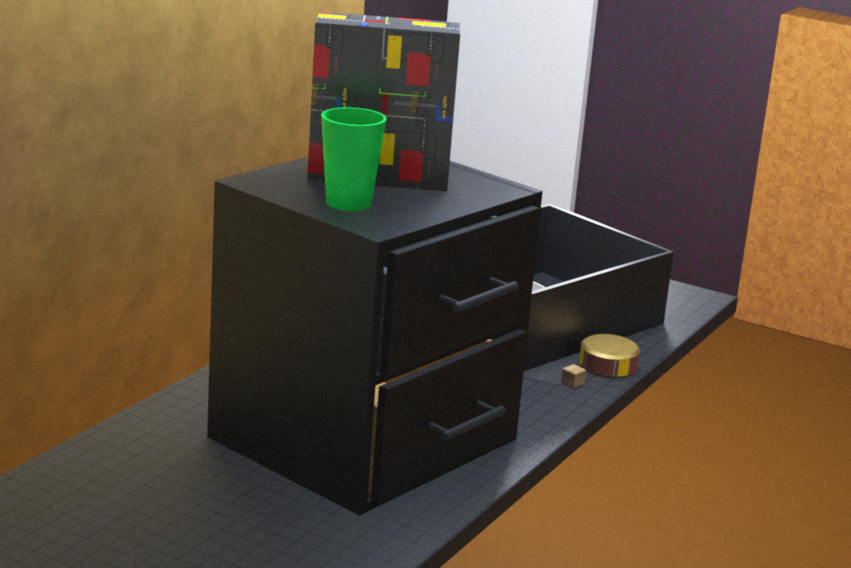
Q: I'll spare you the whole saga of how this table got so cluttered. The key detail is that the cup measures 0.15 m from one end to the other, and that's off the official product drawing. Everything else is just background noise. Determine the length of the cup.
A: 0.15 m
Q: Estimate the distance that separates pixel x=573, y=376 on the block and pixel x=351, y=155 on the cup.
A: 0.72 m
